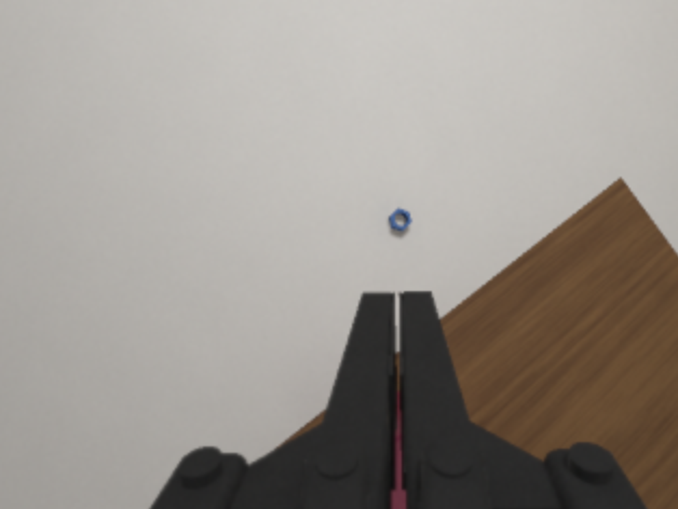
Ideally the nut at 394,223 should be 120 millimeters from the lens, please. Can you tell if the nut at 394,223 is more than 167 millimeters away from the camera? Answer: yes
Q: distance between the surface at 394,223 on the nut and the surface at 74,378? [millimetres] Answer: ~143 millimeters
